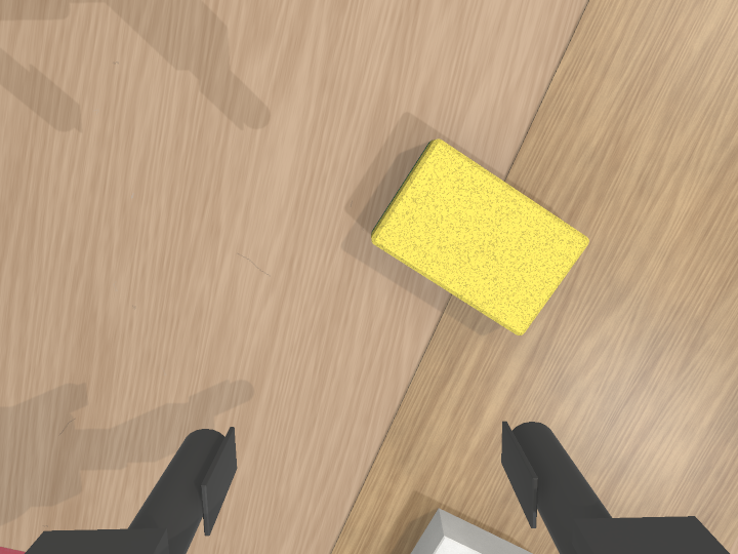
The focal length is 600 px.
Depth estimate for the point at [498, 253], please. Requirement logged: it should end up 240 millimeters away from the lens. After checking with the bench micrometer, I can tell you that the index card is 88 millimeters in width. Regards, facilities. Approximately 293 millimeters.
